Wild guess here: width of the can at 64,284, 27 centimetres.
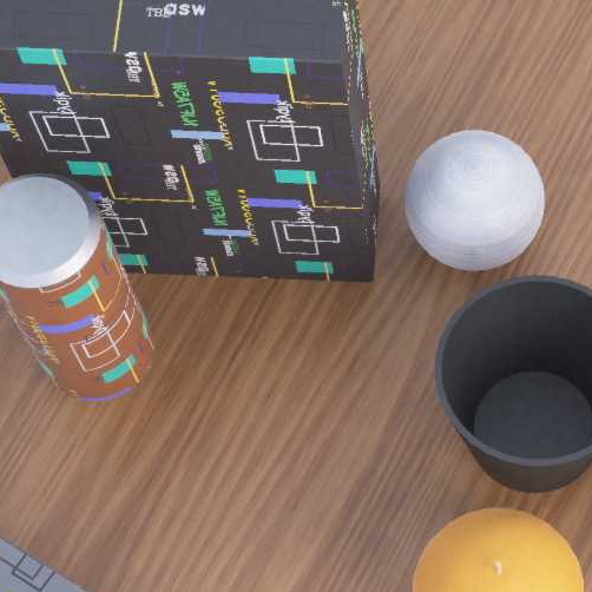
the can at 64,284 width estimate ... 5 centimetres
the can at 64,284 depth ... 74.7 centimetres
